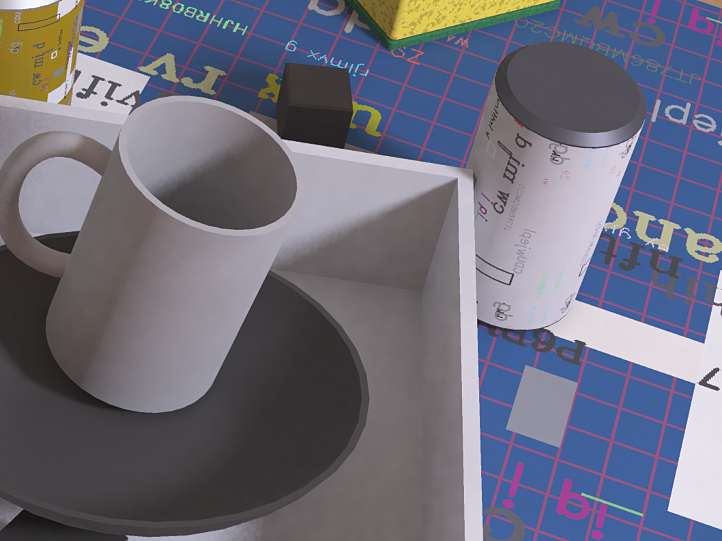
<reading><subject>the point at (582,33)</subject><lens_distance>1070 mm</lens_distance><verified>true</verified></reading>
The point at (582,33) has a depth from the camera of 1070 mm.
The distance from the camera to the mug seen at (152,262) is 730 mm.
